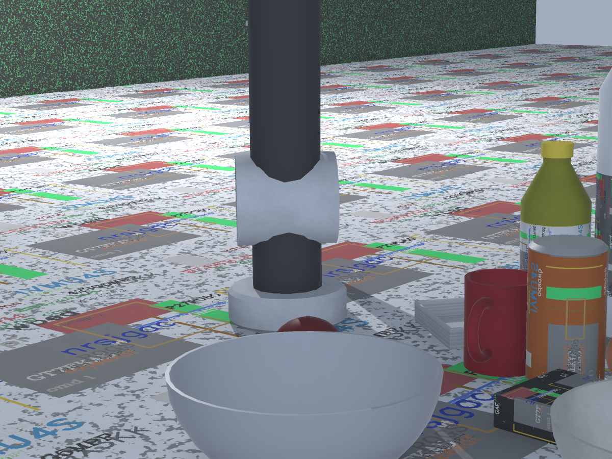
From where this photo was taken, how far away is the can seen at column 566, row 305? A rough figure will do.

105cm

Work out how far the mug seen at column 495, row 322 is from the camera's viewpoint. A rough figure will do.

110cm

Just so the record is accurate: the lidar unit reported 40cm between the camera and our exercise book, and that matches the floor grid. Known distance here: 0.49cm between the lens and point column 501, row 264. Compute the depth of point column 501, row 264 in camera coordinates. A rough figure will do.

It looks closer to 154cm, so I'd double-check that 0.49cm.

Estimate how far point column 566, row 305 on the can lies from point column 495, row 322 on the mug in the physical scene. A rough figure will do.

8cm

